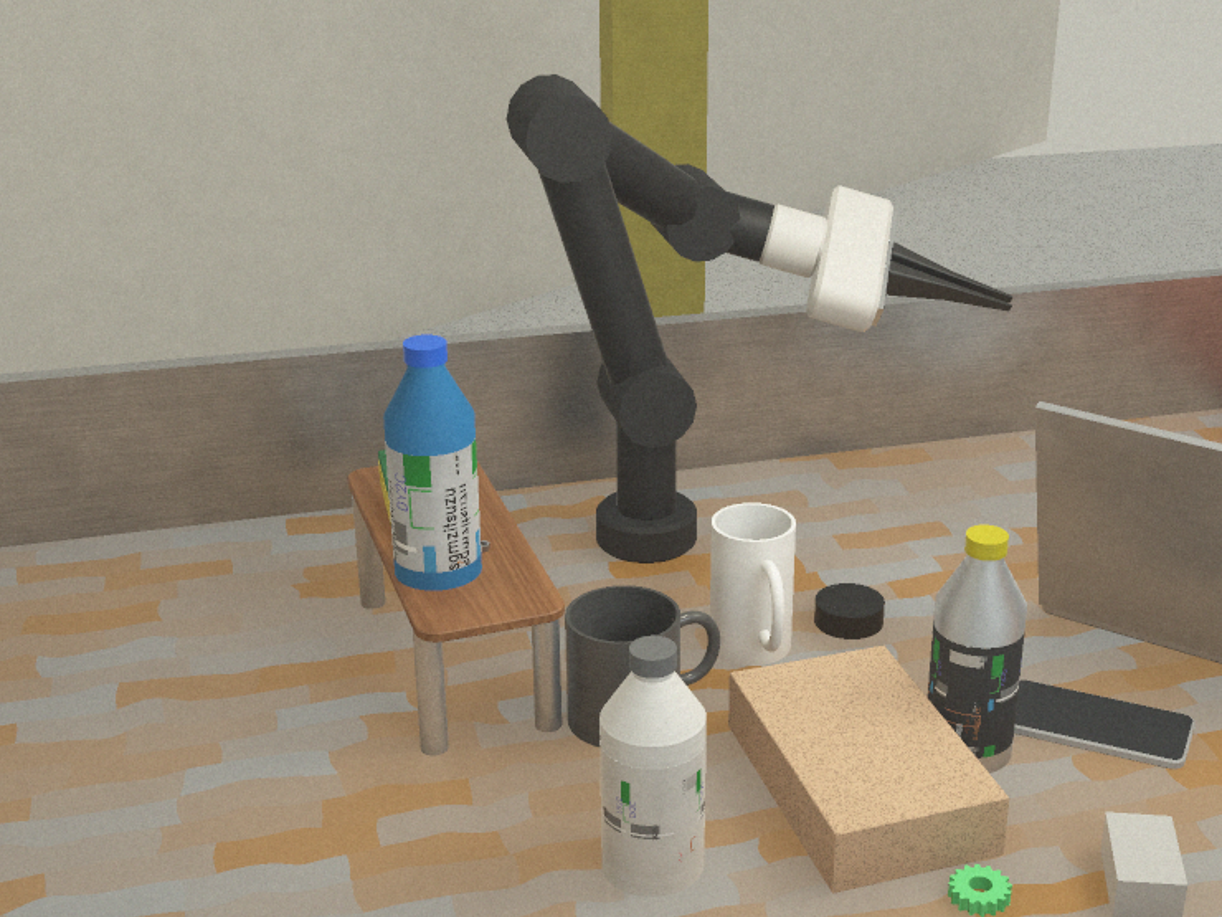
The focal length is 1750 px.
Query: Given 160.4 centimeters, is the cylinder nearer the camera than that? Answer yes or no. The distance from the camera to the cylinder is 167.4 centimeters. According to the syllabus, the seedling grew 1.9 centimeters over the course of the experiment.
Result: no
